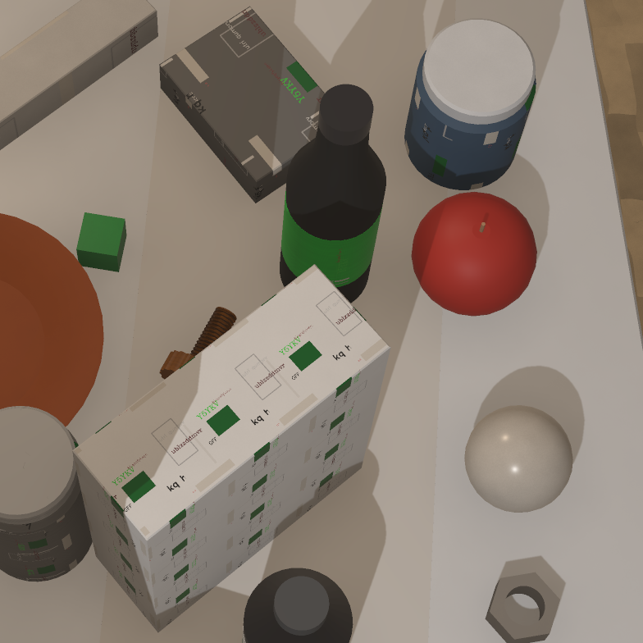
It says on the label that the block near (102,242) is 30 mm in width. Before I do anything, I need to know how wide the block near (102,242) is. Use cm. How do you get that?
Physical size = 3.0 cm (from the question)
Answer: 3.0 cm
